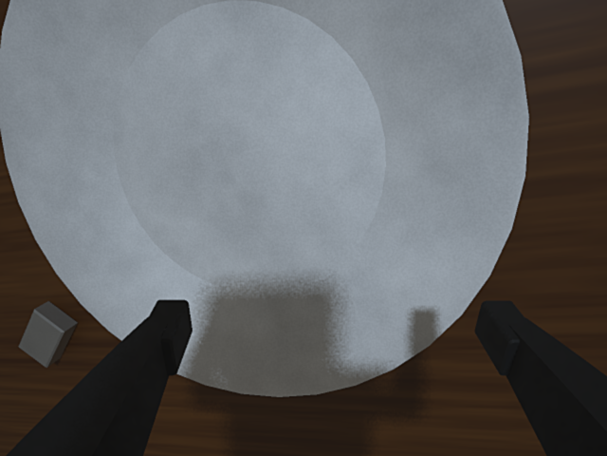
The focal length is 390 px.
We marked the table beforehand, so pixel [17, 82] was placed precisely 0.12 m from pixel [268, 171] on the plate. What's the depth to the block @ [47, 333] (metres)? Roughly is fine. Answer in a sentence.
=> It's 0.23 m away.
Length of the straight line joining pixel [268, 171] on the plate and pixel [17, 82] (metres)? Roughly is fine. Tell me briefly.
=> Straight line: 0.12 m.
